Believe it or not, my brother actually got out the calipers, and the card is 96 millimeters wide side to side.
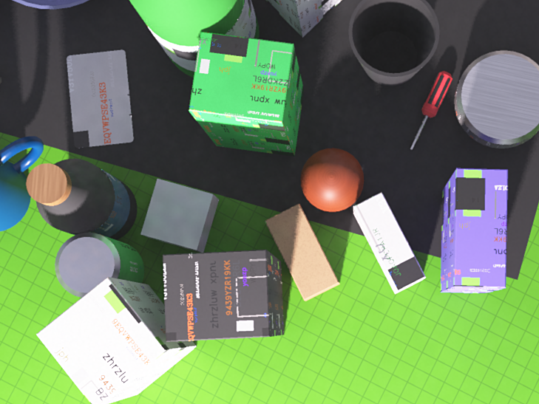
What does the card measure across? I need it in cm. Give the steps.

Physical span ≈ 9.6 cm (given)
Answer: 9.6 cm
